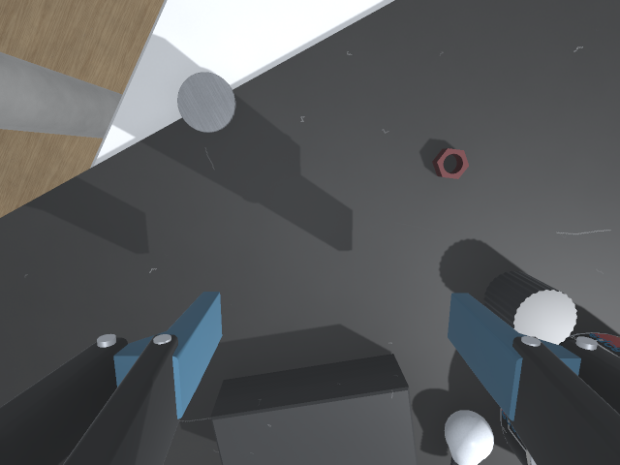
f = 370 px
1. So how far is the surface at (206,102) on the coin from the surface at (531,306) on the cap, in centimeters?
Somewhere around 16.7 cm.
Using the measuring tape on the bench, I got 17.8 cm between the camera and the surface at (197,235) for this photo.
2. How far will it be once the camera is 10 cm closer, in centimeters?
That would be 7.8 cm.
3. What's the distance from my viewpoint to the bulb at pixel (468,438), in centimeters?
Depth: 18 cm.
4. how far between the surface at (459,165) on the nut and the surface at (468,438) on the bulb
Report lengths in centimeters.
Straight line: 13.2 cm.
